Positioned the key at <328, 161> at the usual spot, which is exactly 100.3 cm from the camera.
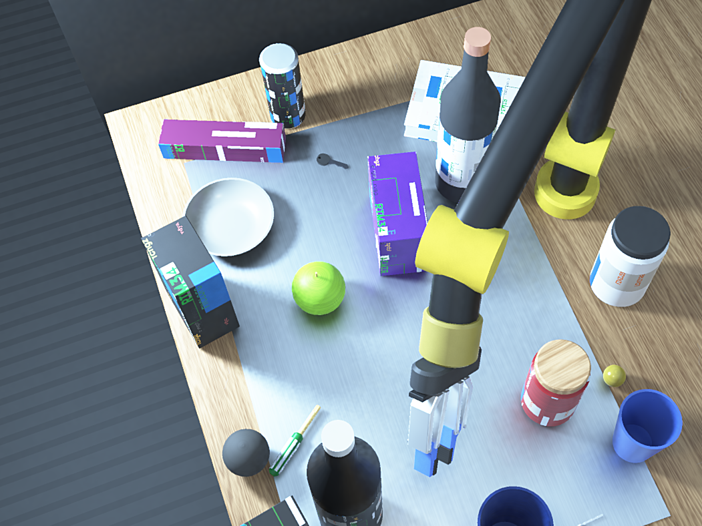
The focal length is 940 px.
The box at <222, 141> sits 99.1 cm from the camera.
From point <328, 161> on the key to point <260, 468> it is 34.1 cm.
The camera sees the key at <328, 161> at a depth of 100.3 cm.
